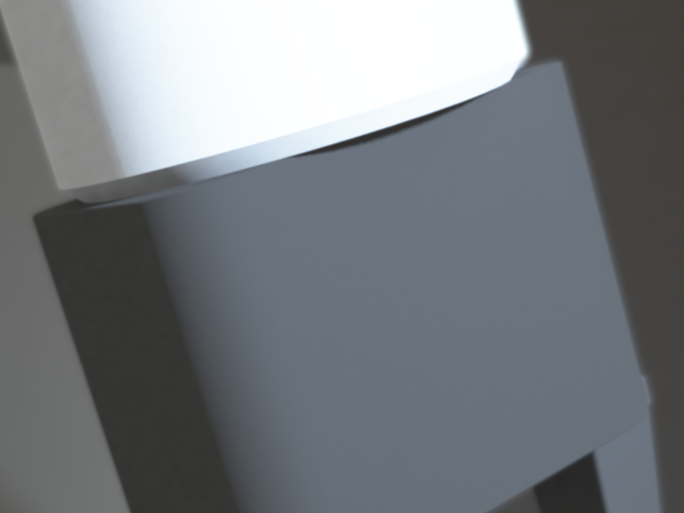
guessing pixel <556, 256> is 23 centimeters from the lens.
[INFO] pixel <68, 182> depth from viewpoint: 18 centimeters
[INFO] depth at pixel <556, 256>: 19 centimeters
